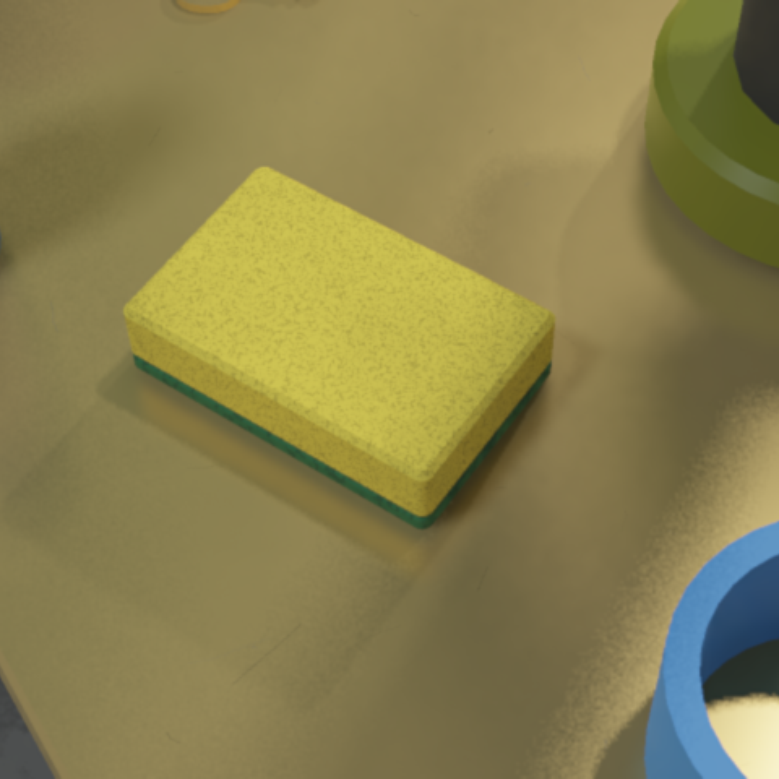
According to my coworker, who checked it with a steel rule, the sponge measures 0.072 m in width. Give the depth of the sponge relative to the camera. 0.522 m
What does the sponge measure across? 0.072 m
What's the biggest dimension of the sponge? 0.107 m
